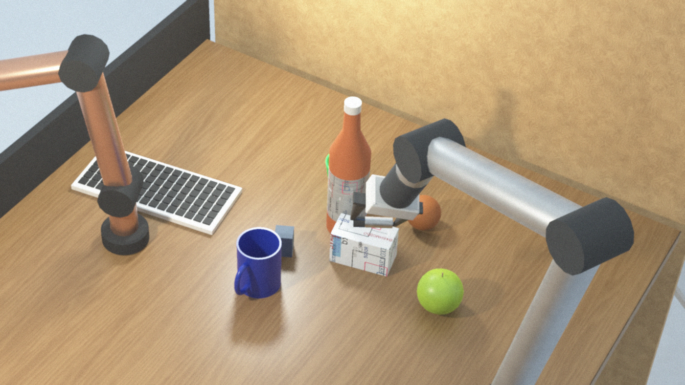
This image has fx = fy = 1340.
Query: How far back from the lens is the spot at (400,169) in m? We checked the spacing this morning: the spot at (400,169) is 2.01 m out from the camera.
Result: 2.01 m
